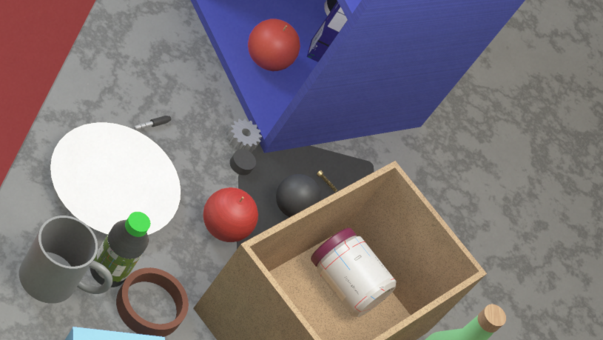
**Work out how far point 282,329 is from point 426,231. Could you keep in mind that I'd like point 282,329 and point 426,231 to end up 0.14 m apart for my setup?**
0.29 m.

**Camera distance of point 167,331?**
2.01 m.

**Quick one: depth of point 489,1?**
2.16 m.

